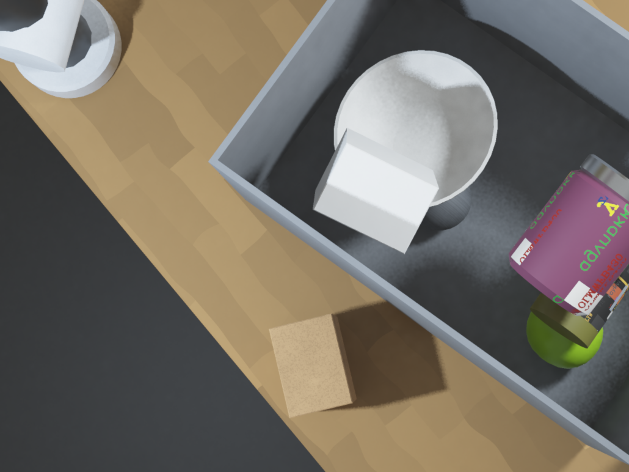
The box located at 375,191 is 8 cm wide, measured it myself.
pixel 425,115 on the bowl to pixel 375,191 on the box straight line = 16 cm.
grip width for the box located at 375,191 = 8 cm.
